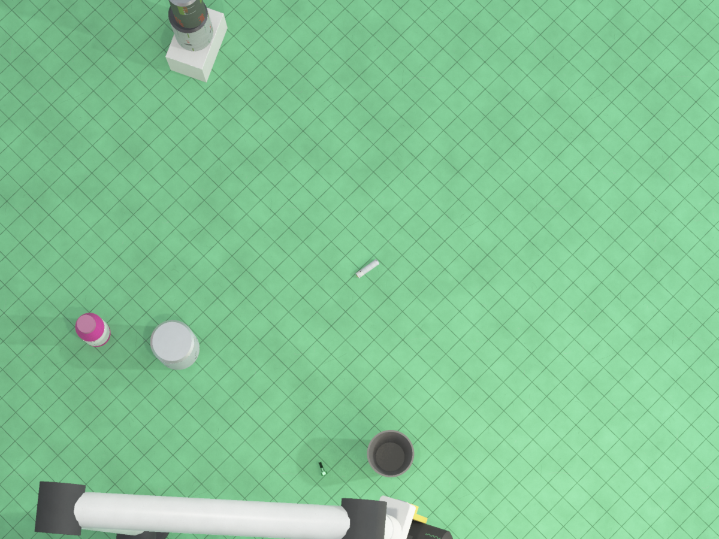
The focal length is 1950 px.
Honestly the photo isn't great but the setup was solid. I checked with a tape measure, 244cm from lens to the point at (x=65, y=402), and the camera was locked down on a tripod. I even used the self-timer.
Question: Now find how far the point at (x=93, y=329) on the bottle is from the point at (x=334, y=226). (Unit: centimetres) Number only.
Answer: 34

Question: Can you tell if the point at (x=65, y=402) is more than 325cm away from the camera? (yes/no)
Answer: no

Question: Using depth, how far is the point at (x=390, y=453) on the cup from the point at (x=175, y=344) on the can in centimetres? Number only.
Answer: 30

